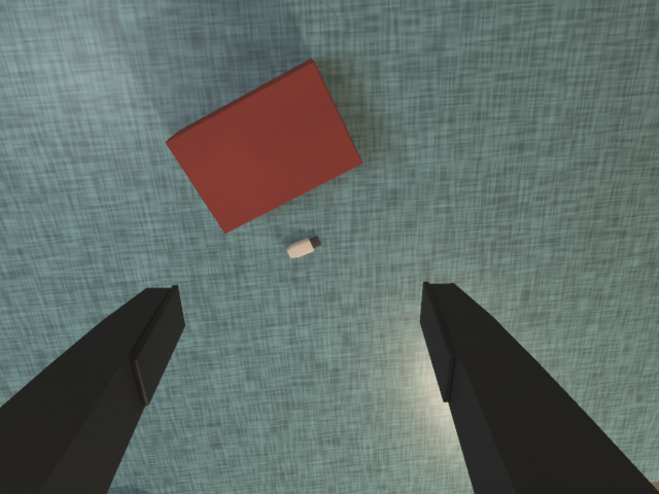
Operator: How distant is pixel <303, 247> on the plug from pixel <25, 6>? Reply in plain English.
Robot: In the real scene, pixel <303, 247> on the plug and pixel <25, 6> are separated by 243 millimeters, point to point.
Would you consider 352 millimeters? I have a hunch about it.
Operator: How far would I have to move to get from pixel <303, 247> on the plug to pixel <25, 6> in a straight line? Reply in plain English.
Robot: Measured in 3D, the distance from pixel <303, 247> on the plug to pixel <25, 6> is 243 millimeters.
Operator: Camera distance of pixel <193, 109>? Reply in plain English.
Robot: The z-distance from the camera to pixel <193, 109> is 332 millimeters.
